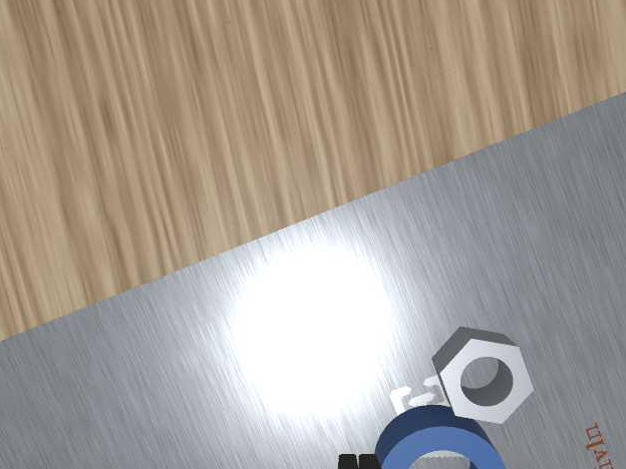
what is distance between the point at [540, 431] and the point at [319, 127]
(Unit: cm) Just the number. 16.1
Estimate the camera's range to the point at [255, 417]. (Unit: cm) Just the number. 21.1
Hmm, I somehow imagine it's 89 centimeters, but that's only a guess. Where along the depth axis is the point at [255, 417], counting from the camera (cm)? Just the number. 21.1
